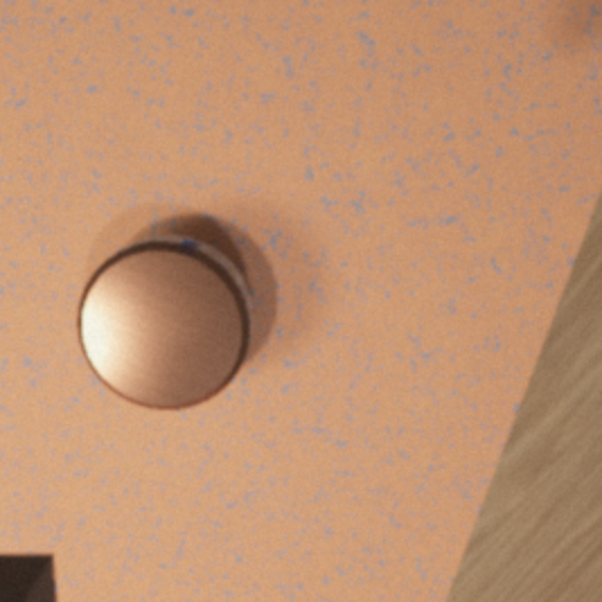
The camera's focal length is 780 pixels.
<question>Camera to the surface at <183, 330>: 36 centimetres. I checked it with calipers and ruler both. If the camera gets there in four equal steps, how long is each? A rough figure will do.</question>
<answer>9 centimetres</answer>
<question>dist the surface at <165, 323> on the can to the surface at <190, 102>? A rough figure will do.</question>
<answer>10 centimetres</answer>
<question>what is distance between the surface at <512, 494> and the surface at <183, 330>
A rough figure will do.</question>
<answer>20 centimetres</answer>
